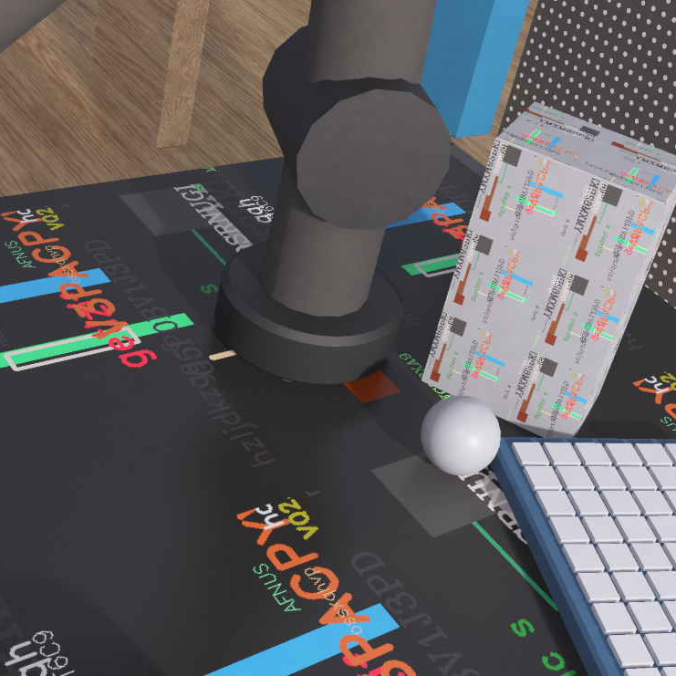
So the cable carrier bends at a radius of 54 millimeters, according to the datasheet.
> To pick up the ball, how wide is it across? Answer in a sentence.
My estimate is 42 millimeters.
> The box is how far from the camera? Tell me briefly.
Around 668 millimeters.
